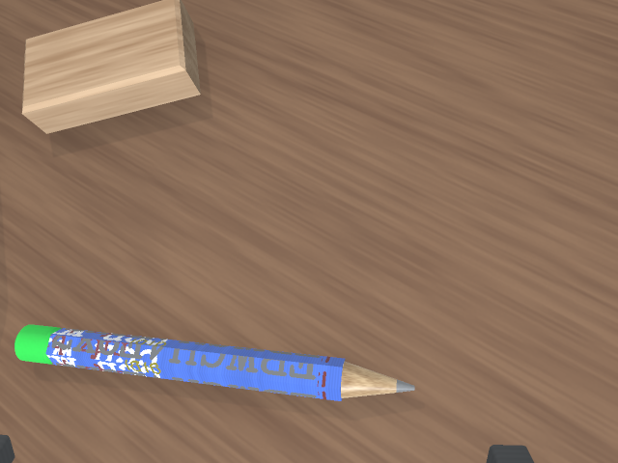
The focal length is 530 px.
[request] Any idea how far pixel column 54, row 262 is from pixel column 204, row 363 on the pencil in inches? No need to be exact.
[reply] about 3 inches
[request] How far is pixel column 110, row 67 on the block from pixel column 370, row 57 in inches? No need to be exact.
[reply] about 3 inches
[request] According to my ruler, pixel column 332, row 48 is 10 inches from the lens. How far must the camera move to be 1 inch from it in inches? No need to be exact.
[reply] 9 inches
